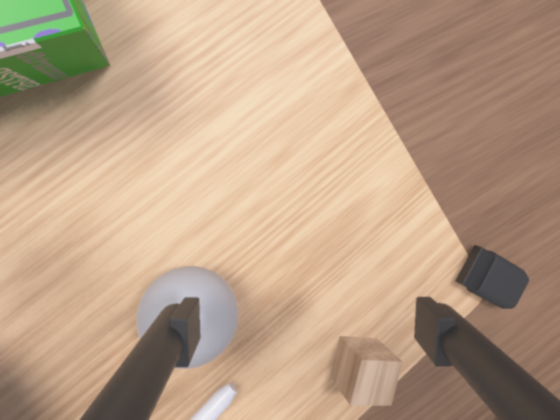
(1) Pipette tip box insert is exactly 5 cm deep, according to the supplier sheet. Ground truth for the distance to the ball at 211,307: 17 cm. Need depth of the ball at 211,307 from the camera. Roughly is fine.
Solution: 17 cm
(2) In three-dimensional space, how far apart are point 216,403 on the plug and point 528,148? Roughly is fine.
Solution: 27 cm
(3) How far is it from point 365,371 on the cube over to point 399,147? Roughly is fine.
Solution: 14 cm
